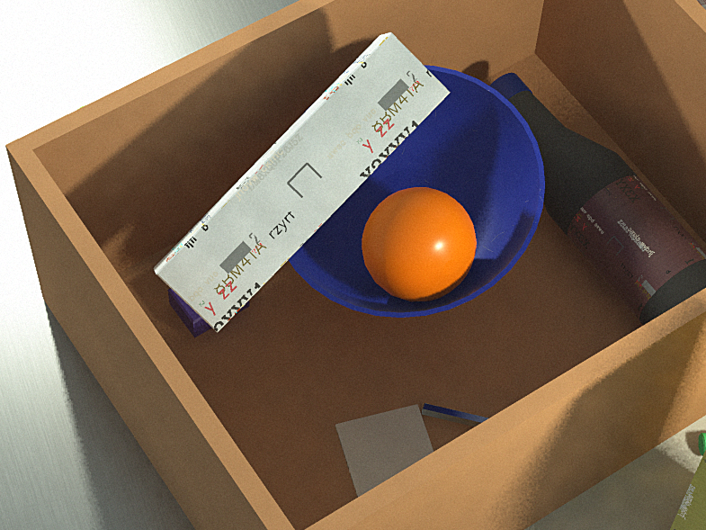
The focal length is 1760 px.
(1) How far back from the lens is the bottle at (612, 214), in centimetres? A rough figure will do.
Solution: ~111 centimeters
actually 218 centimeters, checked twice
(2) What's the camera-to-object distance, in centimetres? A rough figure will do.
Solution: 218 centimeters
